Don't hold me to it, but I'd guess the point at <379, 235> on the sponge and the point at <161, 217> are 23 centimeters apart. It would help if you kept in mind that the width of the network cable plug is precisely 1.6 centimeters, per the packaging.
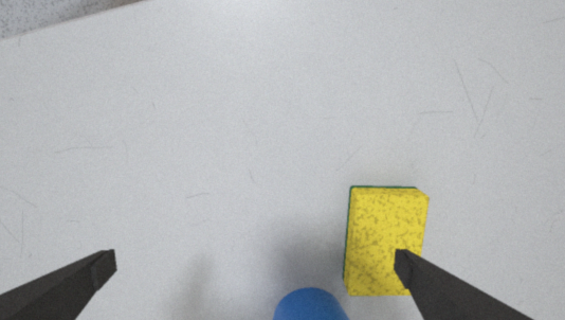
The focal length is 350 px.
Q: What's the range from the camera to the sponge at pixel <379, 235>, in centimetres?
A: Maybe 26.3 centimeters.
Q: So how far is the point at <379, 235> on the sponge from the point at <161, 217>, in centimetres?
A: I get 17.3 centimeters.
